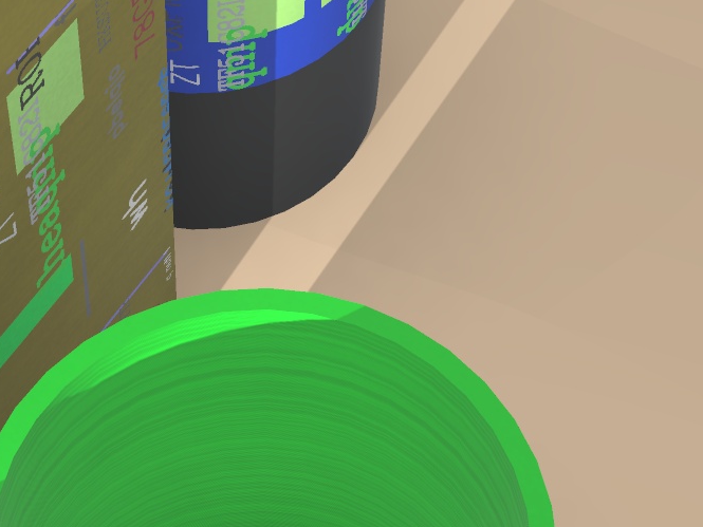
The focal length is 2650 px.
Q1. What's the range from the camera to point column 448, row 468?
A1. about 33.8 cm

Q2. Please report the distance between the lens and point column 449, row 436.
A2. about 33.1 cm

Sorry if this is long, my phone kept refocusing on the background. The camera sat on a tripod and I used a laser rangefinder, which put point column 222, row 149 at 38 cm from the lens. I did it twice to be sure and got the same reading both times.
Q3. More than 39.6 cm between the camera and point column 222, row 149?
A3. nope

